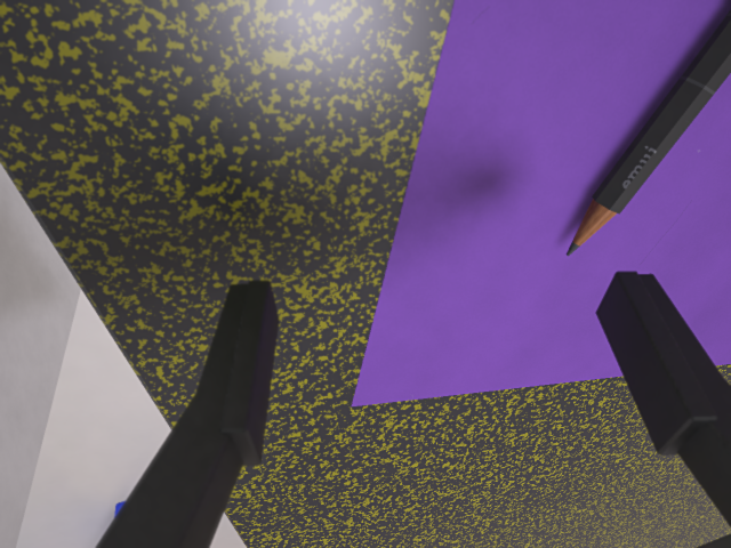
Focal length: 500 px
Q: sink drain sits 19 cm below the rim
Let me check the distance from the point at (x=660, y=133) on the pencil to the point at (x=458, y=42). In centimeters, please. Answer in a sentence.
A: It comes to 7.1 cm.
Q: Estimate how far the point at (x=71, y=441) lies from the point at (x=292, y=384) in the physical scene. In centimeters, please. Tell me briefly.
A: Close to 158.3 cm.
